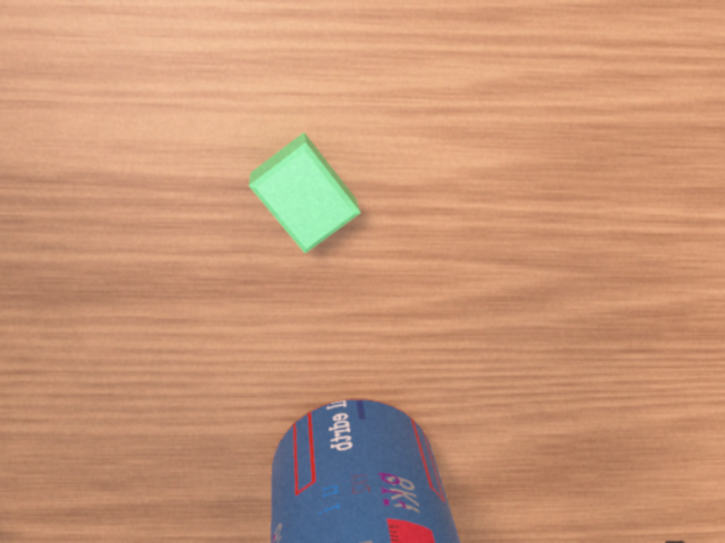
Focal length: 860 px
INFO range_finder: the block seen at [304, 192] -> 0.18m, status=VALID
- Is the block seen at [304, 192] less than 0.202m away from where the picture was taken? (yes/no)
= yes
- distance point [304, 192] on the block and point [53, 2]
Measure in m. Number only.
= 0.063
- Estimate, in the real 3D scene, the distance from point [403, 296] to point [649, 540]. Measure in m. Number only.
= 0.102
